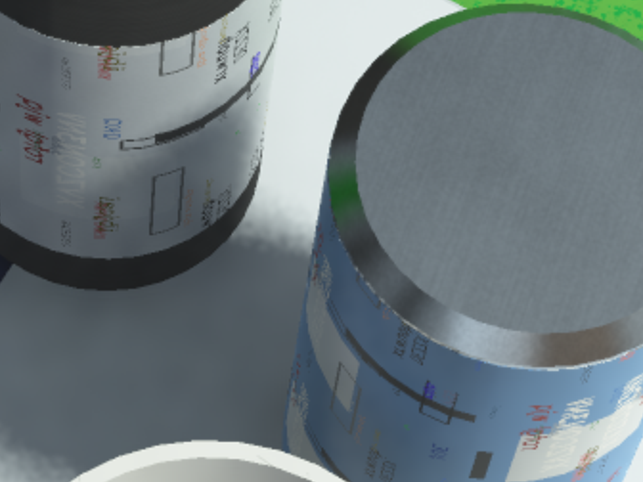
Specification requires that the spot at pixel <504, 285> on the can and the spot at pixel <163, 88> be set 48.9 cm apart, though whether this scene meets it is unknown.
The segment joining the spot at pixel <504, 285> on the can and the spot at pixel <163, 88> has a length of 8.6 cm.
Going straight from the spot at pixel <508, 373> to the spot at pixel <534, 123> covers 4.2 cm.
